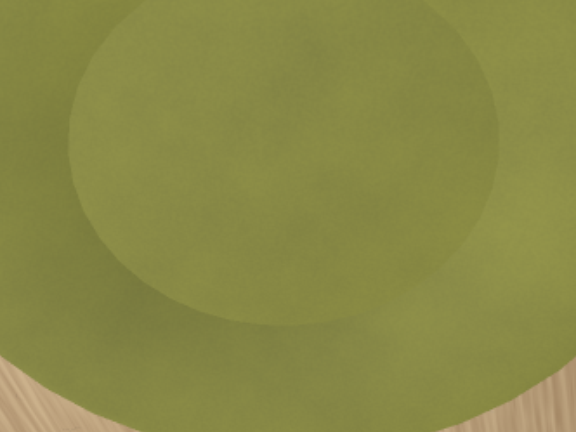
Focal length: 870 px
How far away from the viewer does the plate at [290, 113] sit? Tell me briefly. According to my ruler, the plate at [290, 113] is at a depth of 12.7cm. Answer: Depth: 12.7cm.
